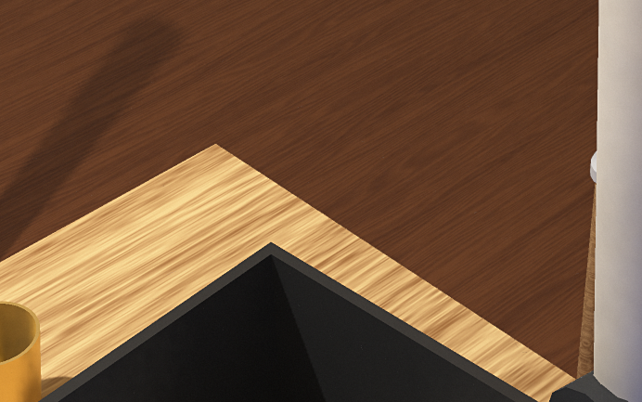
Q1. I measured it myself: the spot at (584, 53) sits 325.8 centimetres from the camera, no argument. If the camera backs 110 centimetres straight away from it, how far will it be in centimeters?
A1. 435.8 centimetres

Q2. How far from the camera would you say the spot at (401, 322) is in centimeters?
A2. roughly 110.5 centimetres

